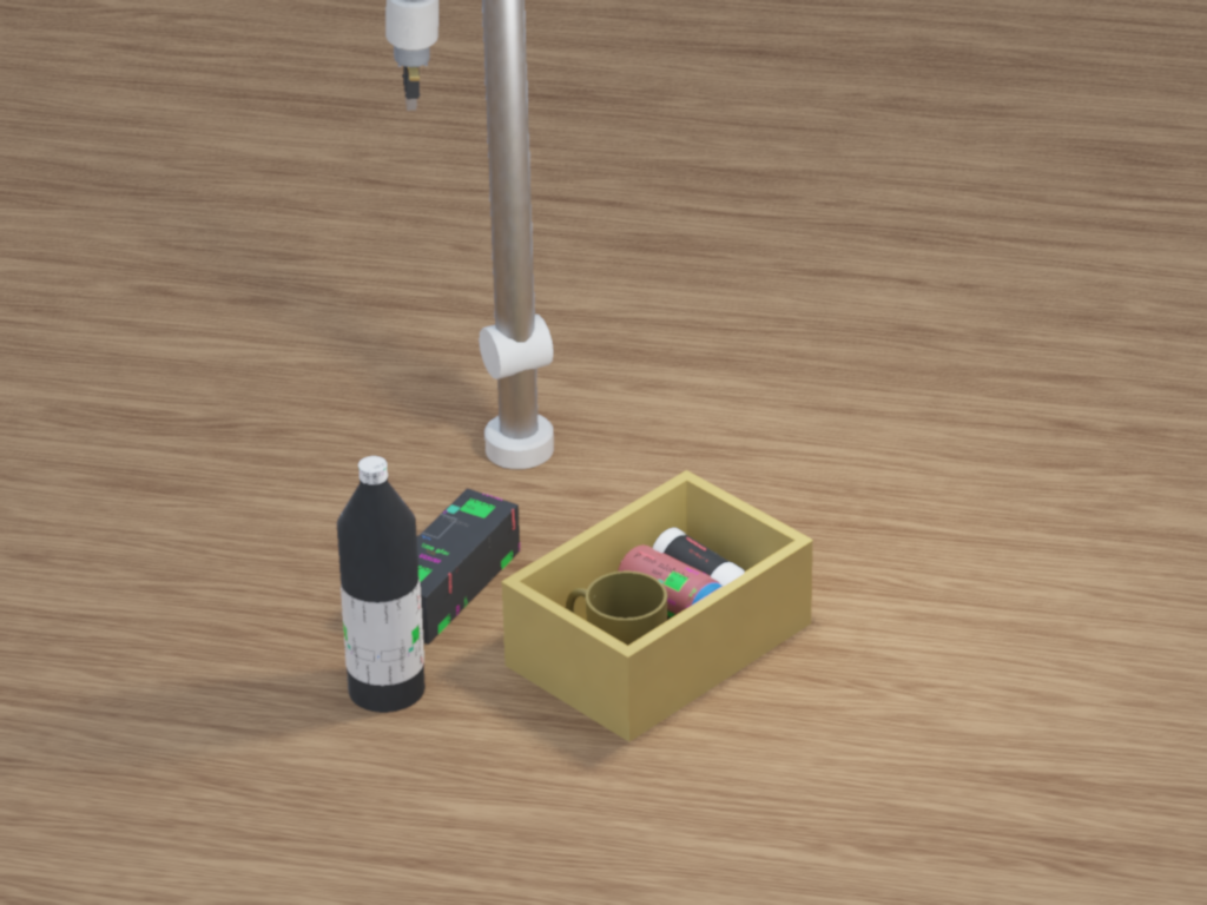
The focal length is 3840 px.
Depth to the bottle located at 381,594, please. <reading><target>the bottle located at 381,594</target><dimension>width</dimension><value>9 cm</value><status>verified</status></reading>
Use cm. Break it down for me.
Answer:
True size = 9.0 cm (as stated)
Opposite edges: (340, 587), (419, 582)
Size in the image = sqrt((419 - 340)^2 + (587 - 582)^2) = 79 px
Depth = focal length * true size / size in the image = 3840 * 9.0 / 79 = 437.5 cm
